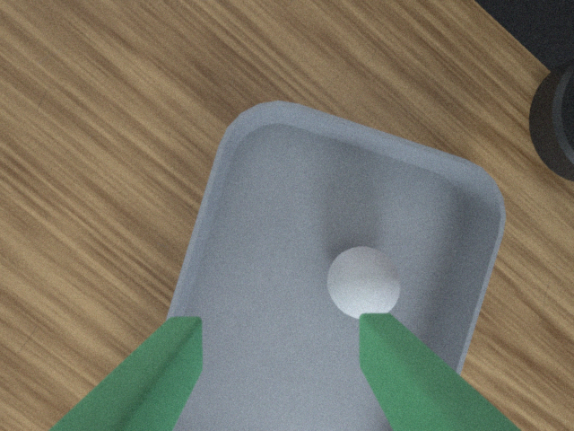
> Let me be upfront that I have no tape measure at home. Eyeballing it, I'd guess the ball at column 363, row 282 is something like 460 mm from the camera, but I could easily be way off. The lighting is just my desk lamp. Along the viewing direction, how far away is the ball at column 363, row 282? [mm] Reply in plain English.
Roughly 154 mm.
